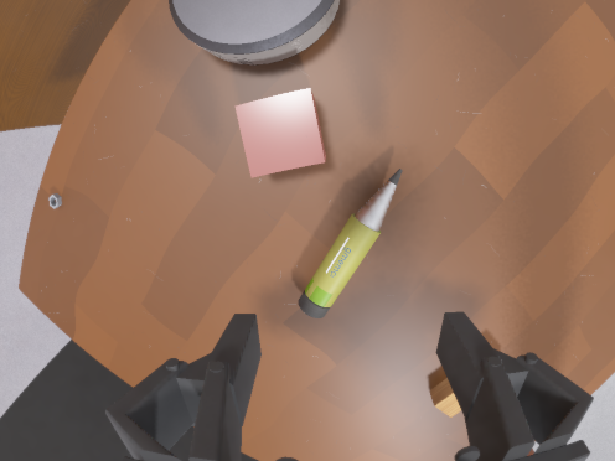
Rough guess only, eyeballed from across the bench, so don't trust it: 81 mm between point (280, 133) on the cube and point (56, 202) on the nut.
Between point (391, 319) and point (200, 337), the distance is 136 mm.
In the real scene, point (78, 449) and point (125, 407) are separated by 488 mm, point to point.
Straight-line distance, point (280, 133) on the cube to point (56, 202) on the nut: 179 mm.
